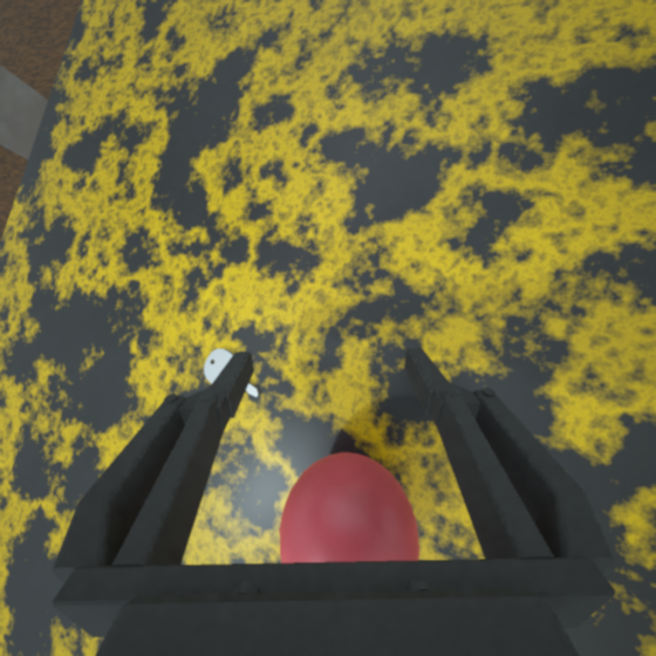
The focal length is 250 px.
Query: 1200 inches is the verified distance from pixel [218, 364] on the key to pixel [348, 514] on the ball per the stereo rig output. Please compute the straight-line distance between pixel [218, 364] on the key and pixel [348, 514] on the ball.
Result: It looks closer to 5.3 inches, so I'd double-check that 1200 inches.
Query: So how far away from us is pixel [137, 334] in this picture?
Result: It's roughly 8.4 inches from the lens.
